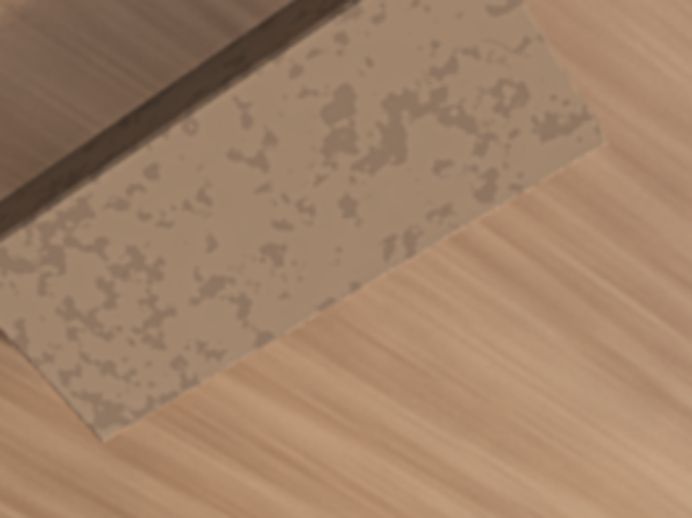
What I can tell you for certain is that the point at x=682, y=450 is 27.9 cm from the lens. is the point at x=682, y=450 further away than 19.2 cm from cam yes
